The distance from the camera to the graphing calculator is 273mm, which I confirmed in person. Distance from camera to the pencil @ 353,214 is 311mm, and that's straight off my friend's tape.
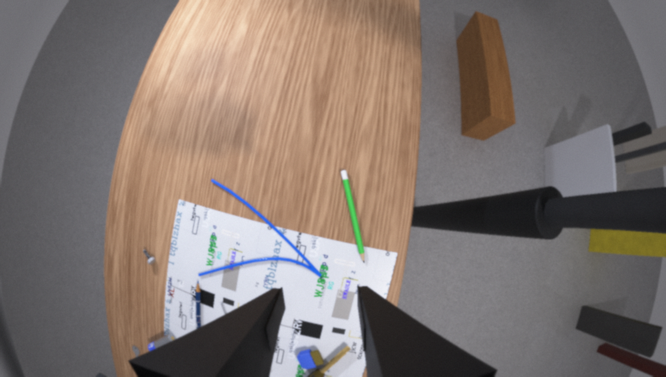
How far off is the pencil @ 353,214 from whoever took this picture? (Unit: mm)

311mm.

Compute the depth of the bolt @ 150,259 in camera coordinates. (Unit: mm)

~299mm.

